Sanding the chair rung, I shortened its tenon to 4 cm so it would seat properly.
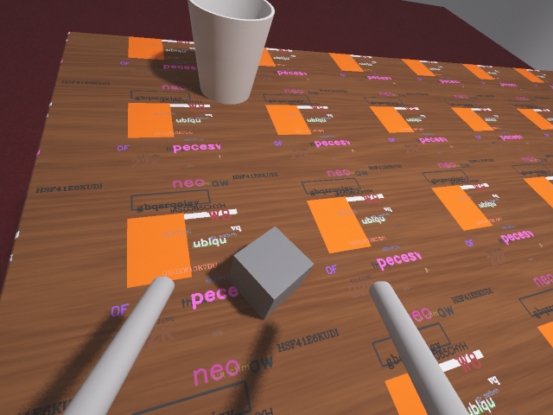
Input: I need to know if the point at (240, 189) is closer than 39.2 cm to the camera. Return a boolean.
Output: true
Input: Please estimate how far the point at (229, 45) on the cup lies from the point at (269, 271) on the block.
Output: 23.3 cm
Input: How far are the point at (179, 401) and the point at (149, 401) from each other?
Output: 1.6 cm
